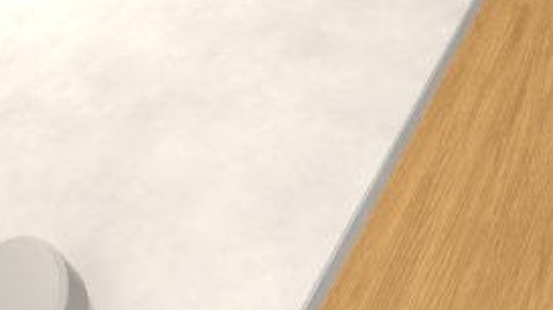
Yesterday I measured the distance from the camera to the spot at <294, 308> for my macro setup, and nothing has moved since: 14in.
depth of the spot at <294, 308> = 14in
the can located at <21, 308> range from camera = 13in
